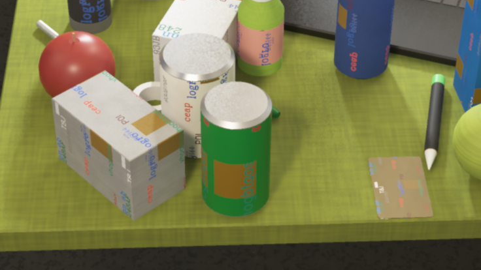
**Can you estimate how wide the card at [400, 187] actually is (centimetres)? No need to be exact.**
5 cm.

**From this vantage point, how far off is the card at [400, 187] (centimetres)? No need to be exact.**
123 cm.

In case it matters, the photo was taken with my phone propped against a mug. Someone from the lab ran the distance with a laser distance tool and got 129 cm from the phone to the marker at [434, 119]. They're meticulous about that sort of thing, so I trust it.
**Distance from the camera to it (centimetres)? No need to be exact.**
129 cm.

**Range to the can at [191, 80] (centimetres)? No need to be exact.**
118 cm.

